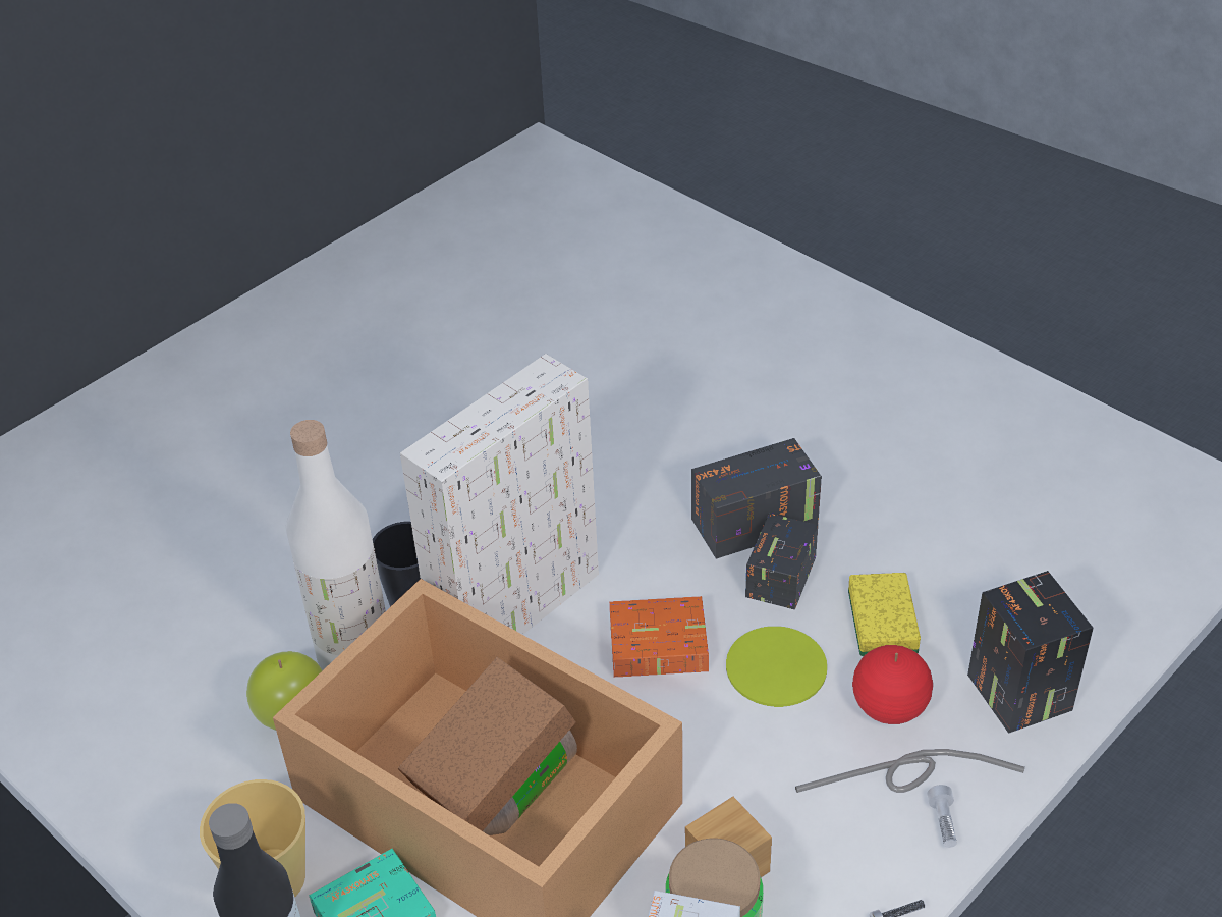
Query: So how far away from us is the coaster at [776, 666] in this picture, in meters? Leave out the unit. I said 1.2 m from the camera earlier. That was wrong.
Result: 1.65
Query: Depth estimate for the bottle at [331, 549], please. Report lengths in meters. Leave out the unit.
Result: 1.53
